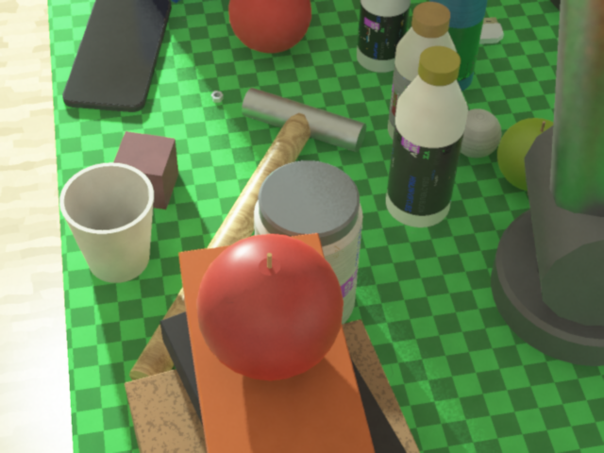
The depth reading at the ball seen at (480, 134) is 0.914 meters.
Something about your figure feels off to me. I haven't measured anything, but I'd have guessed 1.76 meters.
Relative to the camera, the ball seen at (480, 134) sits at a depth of 0.914 meters.
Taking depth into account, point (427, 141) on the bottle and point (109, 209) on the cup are 0.26 meters apart.
